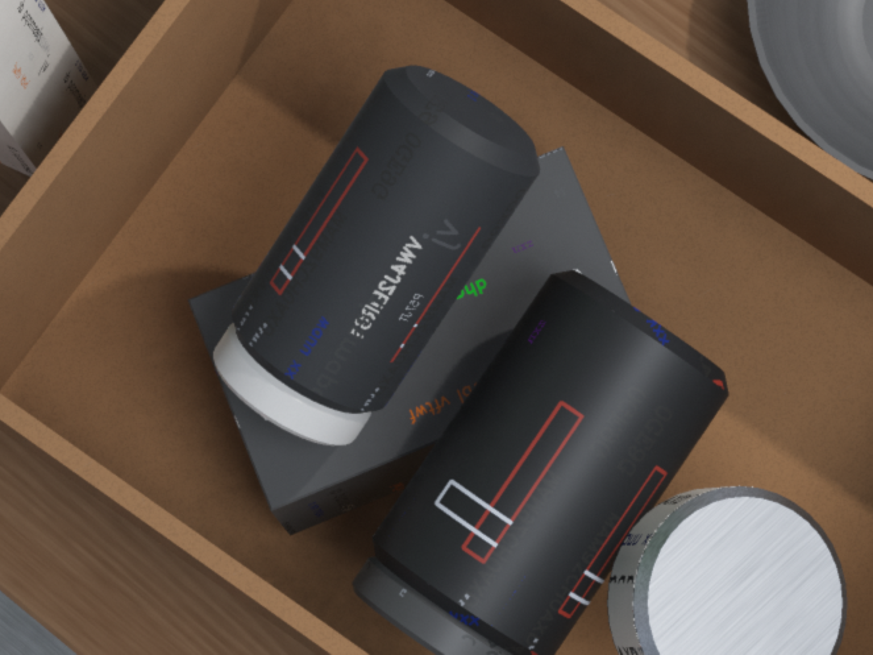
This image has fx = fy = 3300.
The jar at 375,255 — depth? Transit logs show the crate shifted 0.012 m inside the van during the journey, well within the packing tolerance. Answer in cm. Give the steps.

True size ≈ 6.7 cm
Endpoints: (298, 207), (449, 307)
Apparent size = √((449 - 298)² + (307 - 207)²) = 181 px
Depth = focal length × true size / apparent size = 3300 × 6.7 / 181 = 122.2 cm
